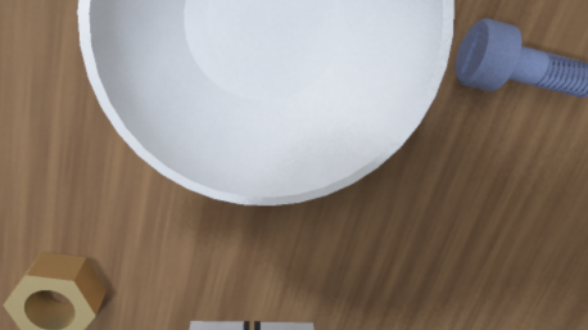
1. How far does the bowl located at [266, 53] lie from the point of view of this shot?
181 mm
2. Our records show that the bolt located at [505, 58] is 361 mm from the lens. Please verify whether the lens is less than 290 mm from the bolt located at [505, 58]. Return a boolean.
false
